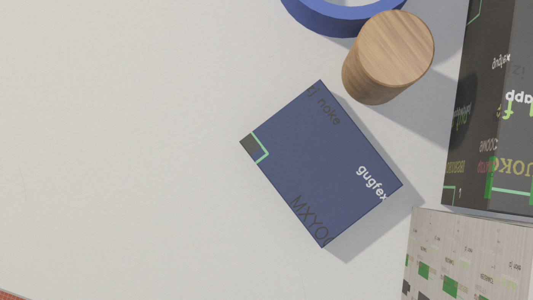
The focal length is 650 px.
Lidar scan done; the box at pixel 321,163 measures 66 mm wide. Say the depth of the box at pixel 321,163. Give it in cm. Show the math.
Actual size ≈ 6.6 cm, as given
Edge pixels: (279, 110), (362, 216)
Apparent size = sqrt((362 - 279)^2 + (216 - 110)^2) = 135 px
Depth = focal length * actual size / apparent size = 650 * 6.6 / 135 = 31.8 cm
